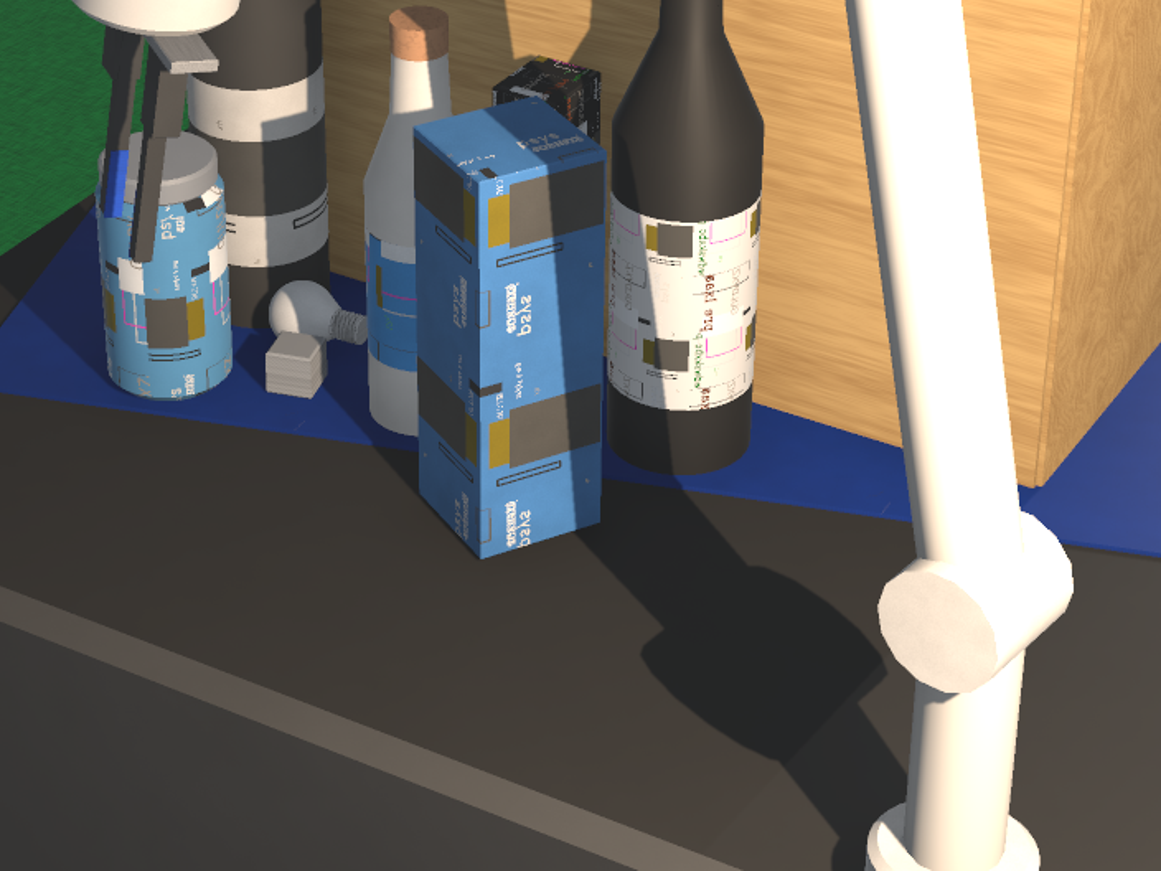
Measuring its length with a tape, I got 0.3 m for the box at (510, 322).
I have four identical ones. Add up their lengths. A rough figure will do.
1.2 m
